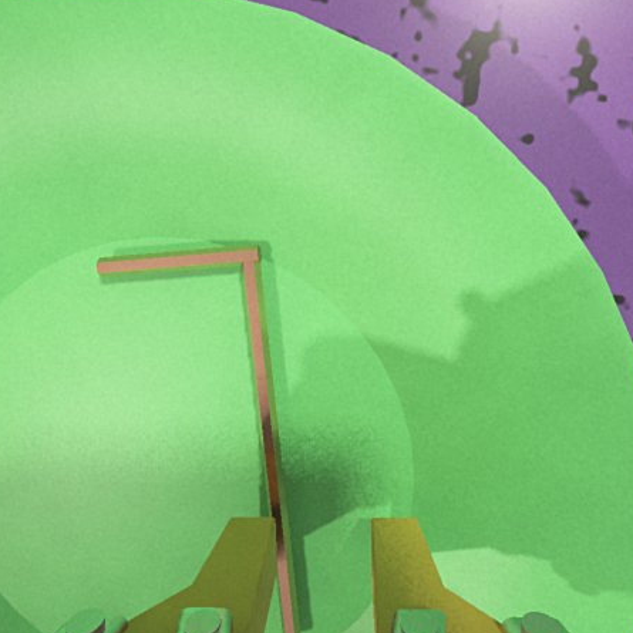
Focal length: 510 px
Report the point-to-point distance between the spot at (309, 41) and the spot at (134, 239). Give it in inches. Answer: 1.8
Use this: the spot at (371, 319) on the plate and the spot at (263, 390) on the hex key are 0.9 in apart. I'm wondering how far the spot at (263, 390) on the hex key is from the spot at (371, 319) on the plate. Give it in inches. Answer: 0.9
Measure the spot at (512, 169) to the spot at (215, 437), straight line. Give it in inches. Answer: 2.8
